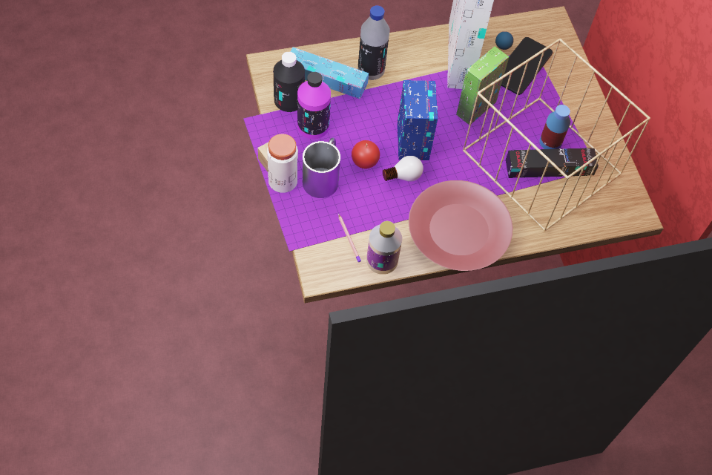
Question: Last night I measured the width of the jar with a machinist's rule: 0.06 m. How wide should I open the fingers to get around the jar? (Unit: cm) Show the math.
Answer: True span ≈ 6.0 cm (your figure)
There's nothing to calculate: the width is 6.0 cm.
